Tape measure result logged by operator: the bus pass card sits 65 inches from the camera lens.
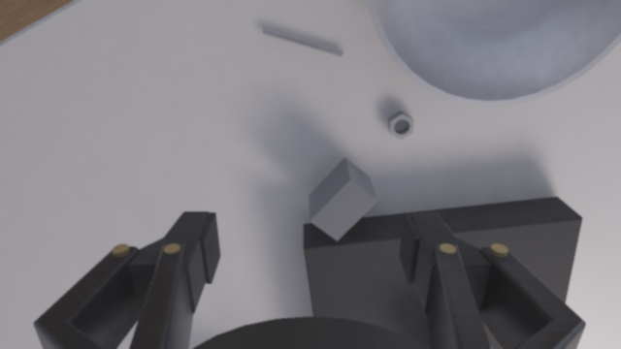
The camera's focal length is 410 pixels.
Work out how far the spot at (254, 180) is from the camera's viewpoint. The spot at (254, 180) sits 9.6 inches from the camera.
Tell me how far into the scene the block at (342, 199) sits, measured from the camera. The block at (342, 199) is at a depth of 8.5 inches.
